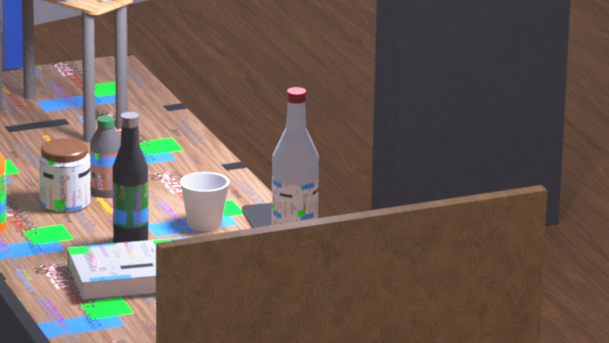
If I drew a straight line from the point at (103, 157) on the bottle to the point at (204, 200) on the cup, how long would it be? 0.23 metres.
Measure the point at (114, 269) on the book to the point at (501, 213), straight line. 0.87 metres.
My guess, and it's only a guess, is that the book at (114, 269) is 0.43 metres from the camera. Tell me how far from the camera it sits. 4.68 metres.
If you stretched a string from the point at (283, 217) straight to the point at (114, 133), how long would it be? 0.42 metres.
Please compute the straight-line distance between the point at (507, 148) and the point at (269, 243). 3.19 metres.
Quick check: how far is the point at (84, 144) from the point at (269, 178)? 2.49 metres.
